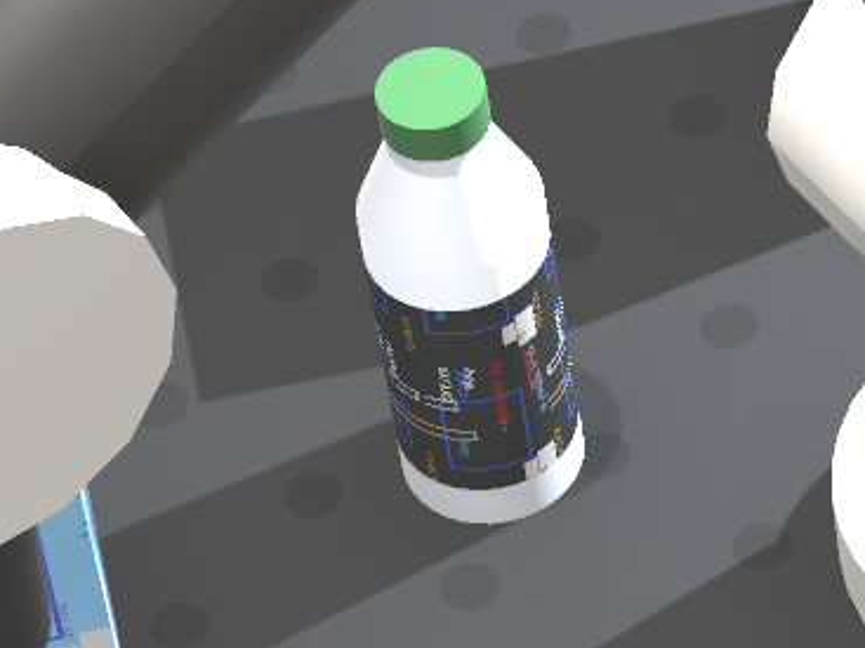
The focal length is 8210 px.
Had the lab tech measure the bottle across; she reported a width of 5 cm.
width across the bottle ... 5 cm
